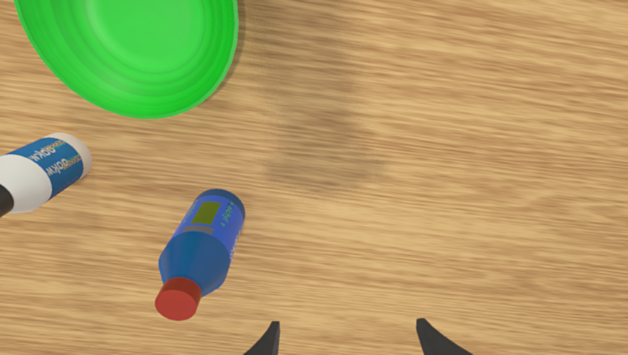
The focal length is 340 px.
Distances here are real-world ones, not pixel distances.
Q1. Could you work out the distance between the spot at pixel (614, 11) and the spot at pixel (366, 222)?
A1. 11.4 inches

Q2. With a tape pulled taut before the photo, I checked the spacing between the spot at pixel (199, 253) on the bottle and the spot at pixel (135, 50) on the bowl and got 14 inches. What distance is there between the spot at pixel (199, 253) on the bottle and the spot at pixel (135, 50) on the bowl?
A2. 14 inches

